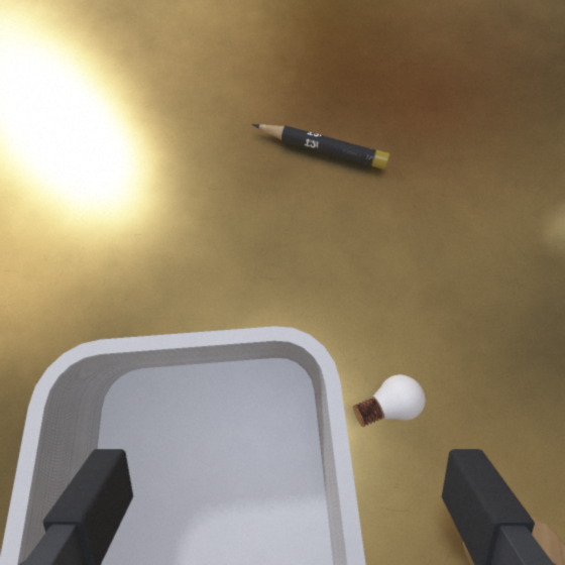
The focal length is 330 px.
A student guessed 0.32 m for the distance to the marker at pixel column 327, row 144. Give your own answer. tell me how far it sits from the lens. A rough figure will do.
0.28 m.
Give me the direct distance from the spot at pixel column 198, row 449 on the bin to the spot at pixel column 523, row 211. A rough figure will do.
0.3 m.
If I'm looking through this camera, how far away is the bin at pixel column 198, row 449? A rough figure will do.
0.2 m.
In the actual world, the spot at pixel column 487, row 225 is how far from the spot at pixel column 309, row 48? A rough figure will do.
0.25 m.
